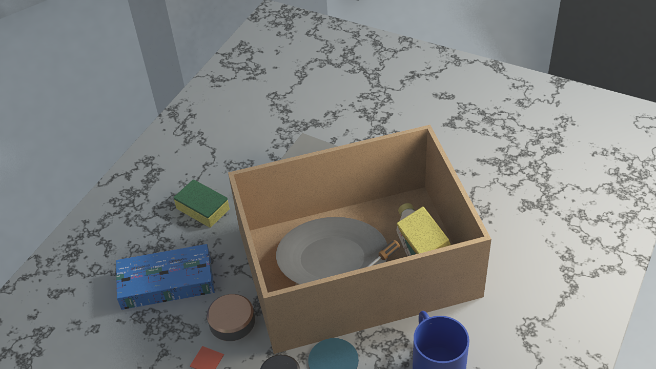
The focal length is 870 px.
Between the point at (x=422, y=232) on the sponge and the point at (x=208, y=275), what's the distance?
0.41 meters
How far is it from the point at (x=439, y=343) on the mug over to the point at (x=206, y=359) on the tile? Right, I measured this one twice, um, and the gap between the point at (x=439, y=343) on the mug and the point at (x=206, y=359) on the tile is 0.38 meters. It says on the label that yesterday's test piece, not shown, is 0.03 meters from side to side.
0.38 meters
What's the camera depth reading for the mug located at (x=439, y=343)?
1.41 meters
